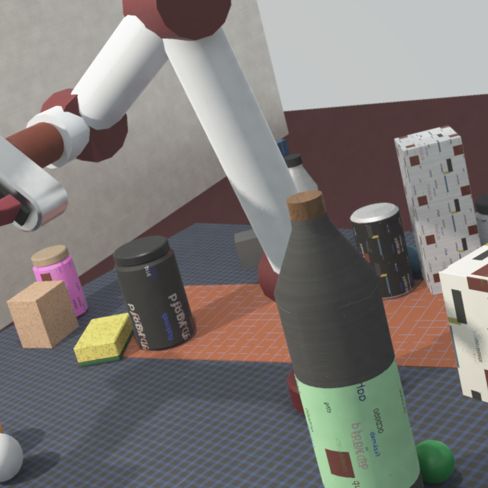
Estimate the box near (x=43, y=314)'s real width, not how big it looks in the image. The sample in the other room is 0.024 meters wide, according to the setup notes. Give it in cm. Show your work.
Distance from the camera: about 148.2 cm
Edges: (15, 324), (71, 305)
Size in pixels = sqrt((71 - 15)^2 + (324 - 305)^2) = 59 px
Focal length: about 920 px
Physical size = distance from the camera * size in pixels / focal length = 148.2 * 59 / 920 = 9.5 cm
